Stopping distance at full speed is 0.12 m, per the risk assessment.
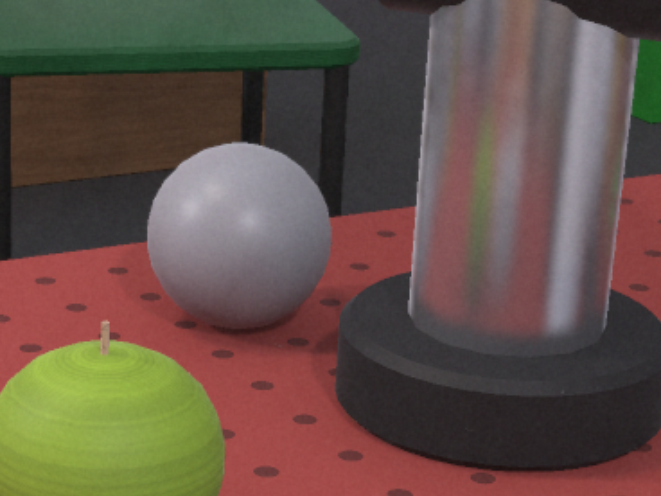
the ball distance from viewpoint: 0.802 m
